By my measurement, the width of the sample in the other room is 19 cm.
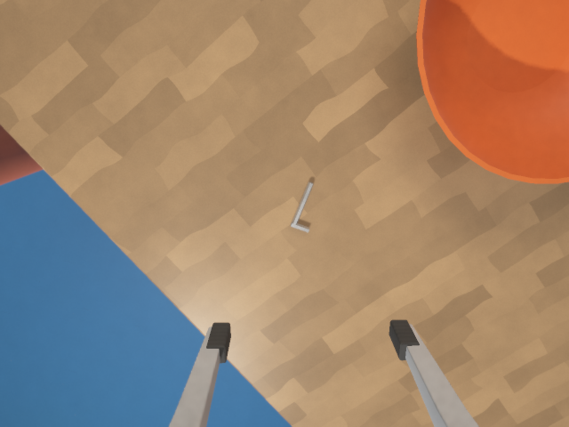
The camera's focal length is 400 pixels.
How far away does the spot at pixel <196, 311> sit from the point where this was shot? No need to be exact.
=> Approximately 31 cm.
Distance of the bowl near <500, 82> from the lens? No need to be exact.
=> Approximately 27 cm.
